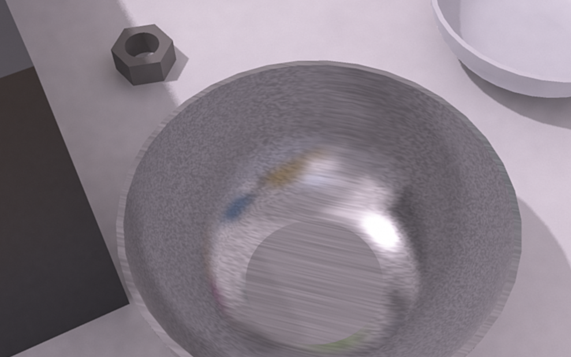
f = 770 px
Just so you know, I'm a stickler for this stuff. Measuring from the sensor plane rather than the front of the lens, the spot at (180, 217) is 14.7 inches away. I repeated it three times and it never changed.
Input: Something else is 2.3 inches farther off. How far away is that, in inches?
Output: 17 inches.
